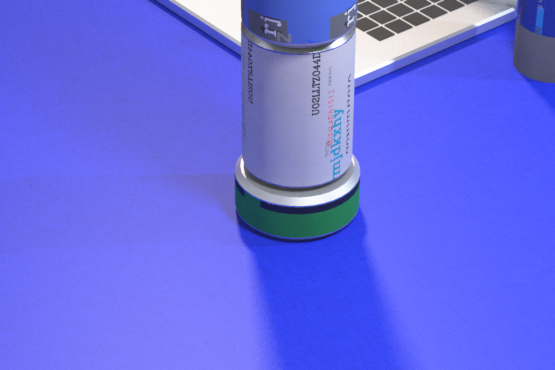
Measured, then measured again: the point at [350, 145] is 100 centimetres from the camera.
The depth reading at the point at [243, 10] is 94 centimetres.
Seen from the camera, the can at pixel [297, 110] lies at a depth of 96 centimetres.
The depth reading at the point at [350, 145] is 100 centimetres.
